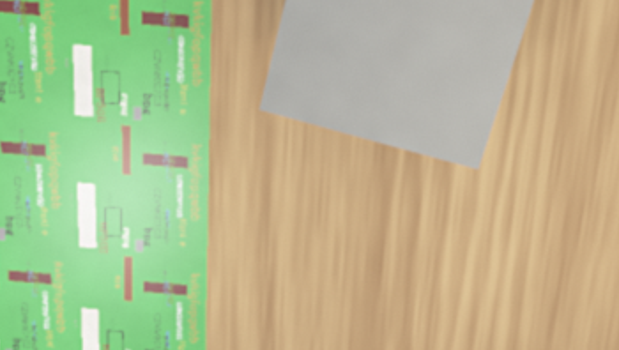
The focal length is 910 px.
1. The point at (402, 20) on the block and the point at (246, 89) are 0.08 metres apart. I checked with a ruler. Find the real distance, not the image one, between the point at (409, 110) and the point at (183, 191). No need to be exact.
I get 0.8 metres.
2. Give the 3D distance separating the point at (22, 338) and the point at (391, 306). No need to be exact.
I get 0.87 metres.
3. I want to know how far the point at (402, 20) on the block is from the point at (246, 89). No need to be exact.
That's given as 0.08 metres.
